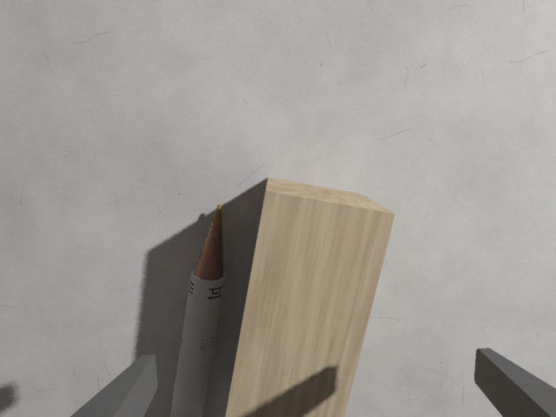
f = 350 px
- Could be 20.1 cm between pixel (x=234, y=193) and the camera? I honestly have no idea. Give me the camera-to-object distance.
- around 19.1 cm
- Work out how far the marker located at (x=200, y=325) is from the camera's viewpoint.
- around 18.5 cm
